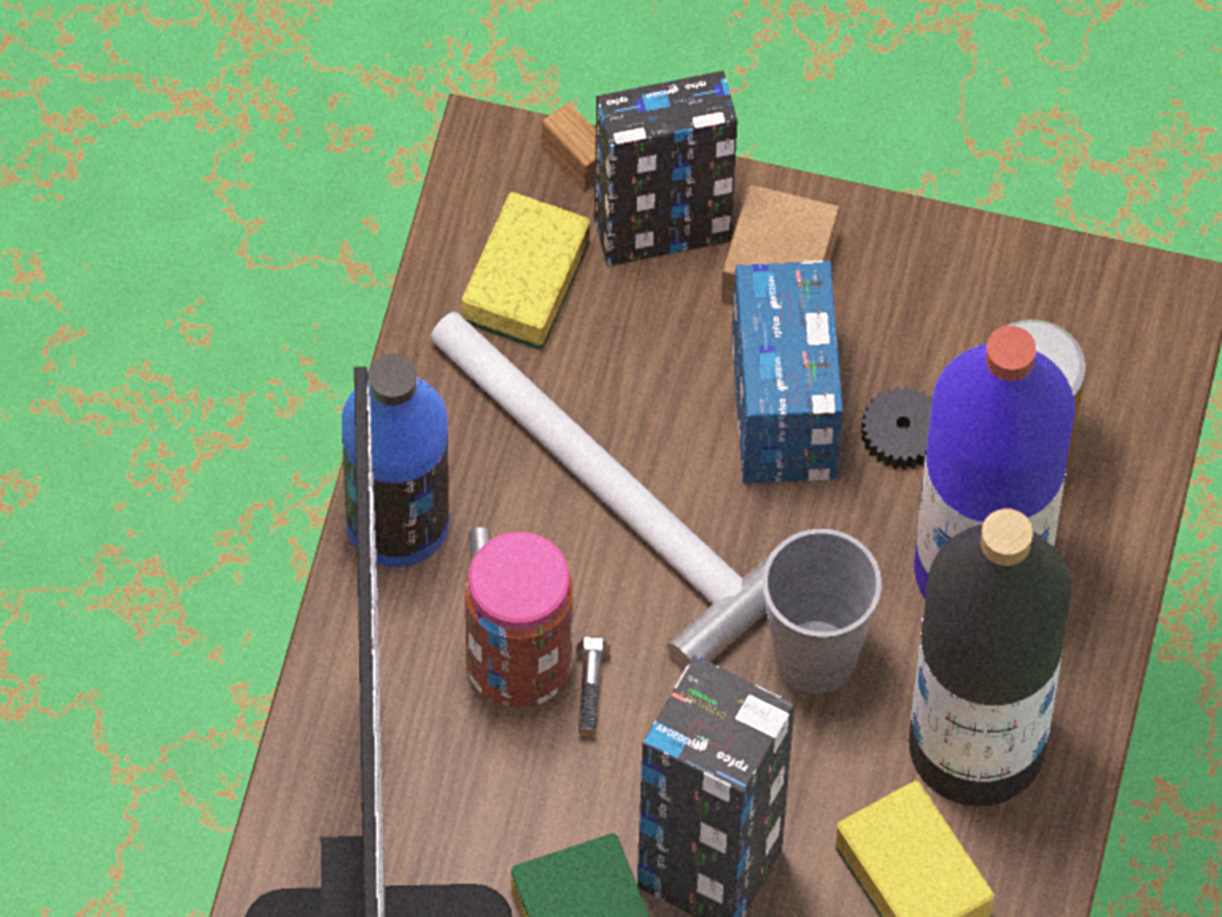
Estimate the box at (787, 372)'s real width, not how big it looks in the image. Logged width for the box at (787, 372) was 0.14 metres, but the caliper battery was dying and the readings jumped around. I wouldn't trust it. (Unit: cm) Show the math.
Distance from the camera ≈ 450.2 cm
Opposite edges: (734, 376), (837, 368)
Size in the image = √((837 − 734)² + (376 − 368)²) = 103 px
Focal length ≈ 7030 px
Real size = distance from the camera × size in the image ÷ focal length = 450.2 × 103 ÷ 7030 = 6.6 cm
